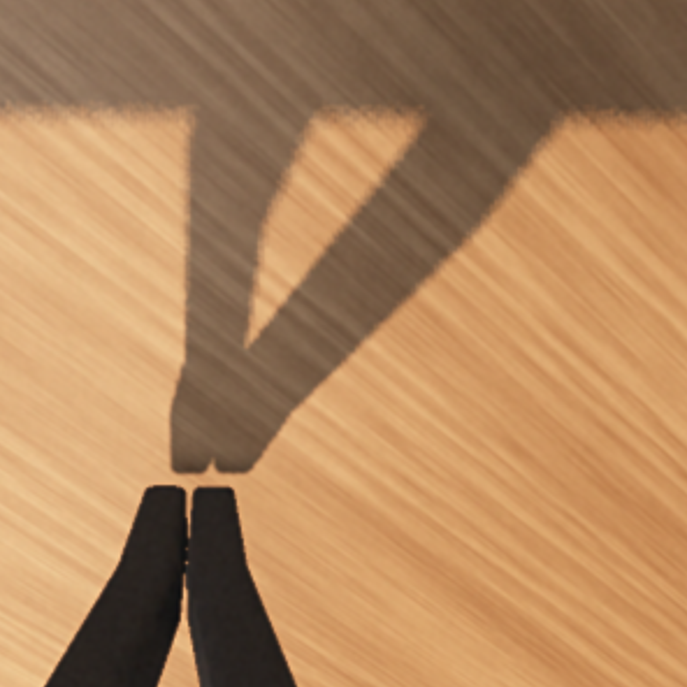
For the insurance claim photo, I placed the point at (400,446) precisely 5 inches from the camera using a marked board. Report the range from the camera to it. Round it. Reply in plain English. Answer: The distance from the camera to the point at (400,446) is 5 inches.
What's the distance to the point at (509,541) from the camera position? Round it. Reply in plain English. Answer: The point at (509,541) sits 5 inches from the camera.
